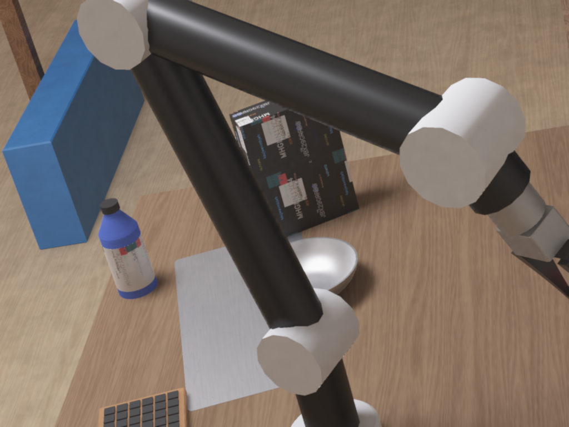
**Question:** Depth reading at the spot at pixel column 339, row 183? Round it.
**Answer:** 2.4 m

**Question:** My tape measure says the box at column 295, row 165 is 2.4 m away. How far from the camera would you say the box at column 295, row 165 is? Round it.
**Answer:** 2.4 m

